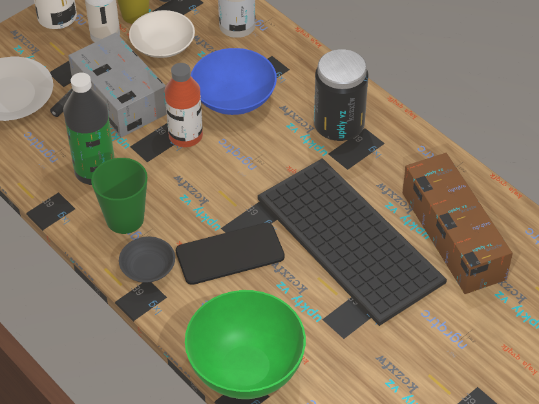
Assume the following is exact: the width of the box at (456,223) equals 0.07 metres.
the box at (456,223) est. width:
0.07 metres
